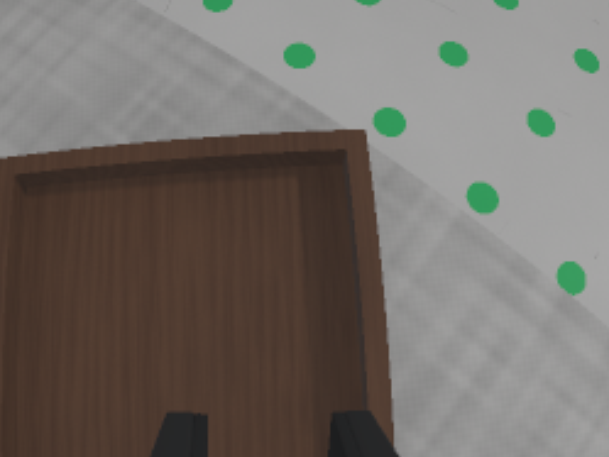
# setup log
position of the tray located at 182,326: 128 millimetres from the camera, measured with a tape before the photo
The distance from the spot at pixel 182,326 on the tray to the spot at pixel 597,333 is 98 millimetres.
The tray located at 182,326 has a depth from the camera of 128 millimetres.
